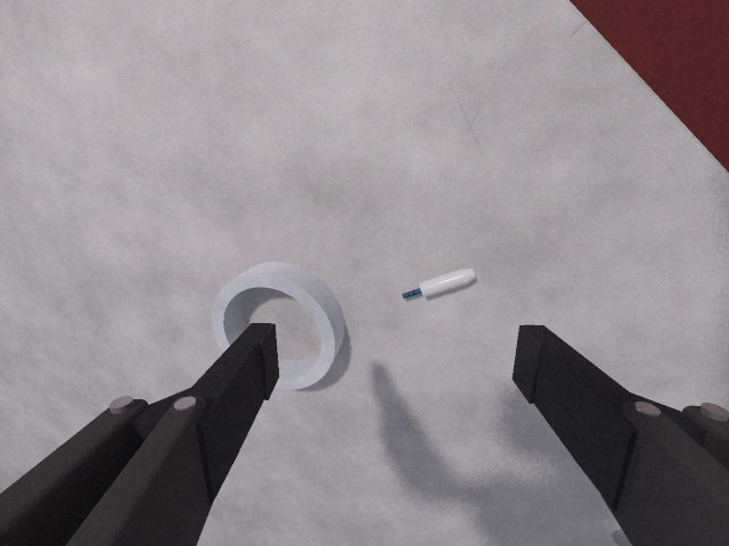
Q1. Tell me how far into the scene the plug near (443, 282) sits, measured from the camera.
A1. I'd estimate 21.1 cm.

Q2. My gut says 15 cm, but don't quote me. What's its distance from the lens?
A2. It's 21.1 cm away.

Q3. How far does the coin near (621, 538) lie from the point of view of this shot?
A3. Approximately 26.3 cm.

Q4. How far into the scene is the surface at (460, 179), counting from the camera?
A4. Roughly 19.6 cm.

